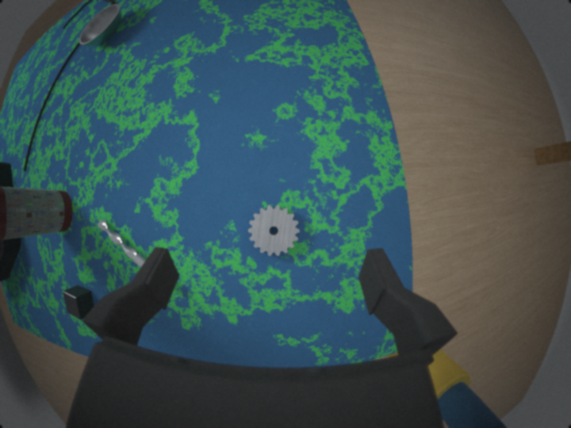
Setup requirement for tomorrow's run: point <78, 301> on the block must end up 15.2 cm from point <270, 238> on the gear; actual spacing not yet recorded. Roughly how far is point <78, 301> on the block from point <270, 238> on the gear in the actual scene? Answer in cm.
~25 cm

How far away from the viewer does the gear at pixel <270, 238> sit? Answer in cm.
~18.6 cm

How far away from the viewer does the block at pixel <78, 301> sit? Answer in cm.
~16.6 cm

